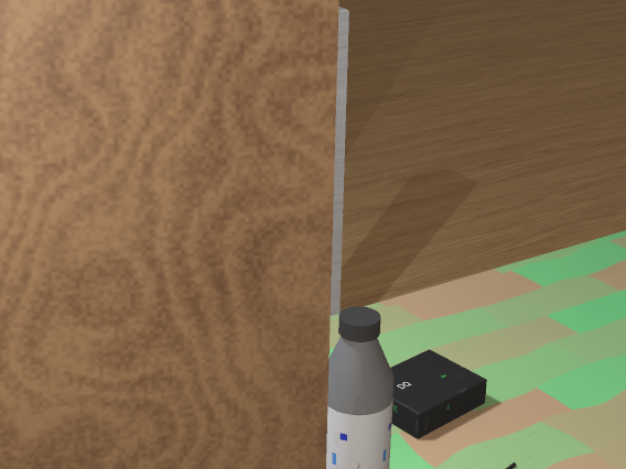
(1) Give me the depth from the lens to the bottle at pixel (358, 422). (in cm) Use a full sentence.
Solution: Relative to the camera, the bottle at pixel (358, 422) sits at a depth of 79 cm.
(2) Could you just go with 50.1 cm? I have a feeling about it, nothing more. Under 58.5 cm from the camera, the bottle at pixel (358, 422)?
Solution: No
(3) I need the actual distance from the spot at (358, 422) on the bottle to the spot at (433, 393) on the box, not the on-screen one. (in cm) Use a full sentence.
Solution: Going straight from the spot at (358, 422) on the bottle to the spot at (433, 393) on the box covers 17.6 cm.
